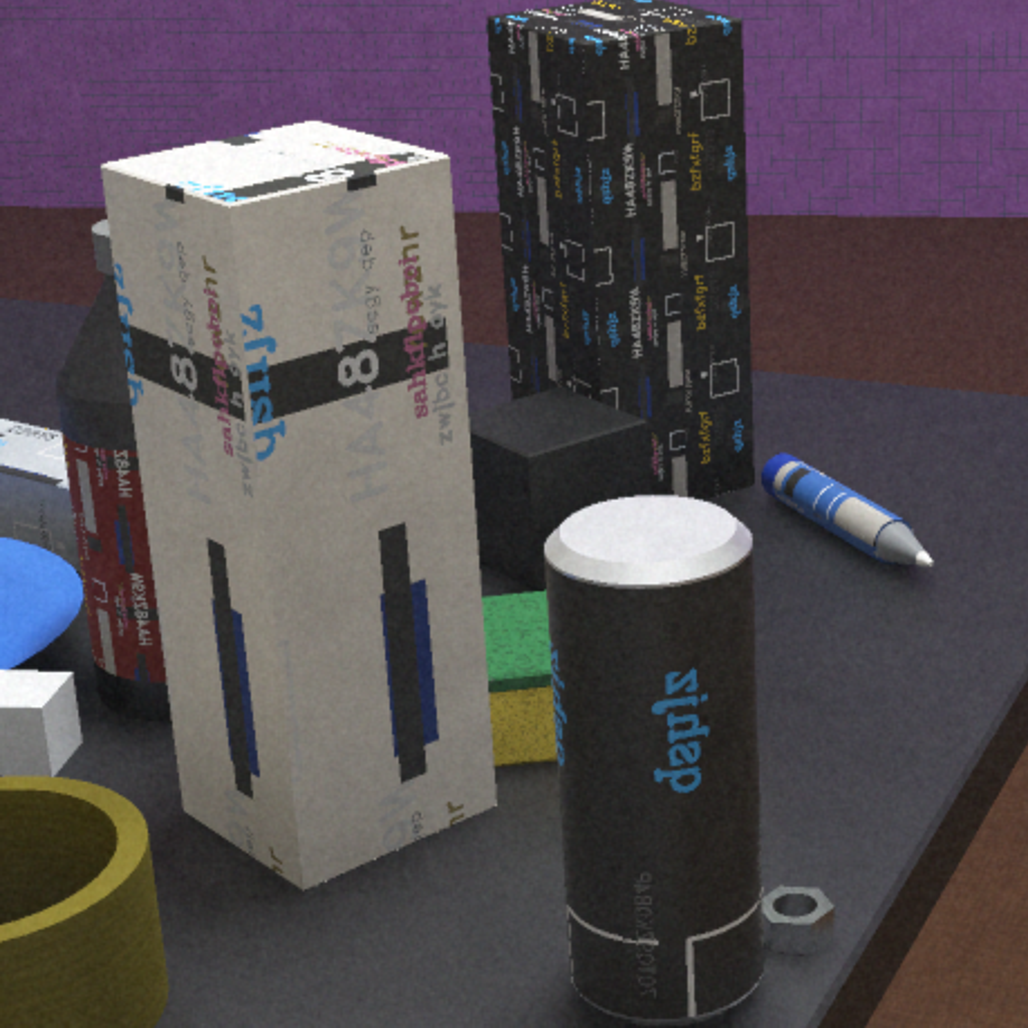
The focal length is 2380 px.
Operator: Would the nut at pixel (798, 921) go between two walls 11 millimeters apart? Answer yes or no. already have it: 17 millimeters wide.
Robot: no
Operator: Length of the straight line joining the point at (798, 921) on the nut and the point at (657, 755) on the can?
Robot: approximately 77 millimeters
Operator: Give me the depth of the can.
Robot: approximately 512 millimeters
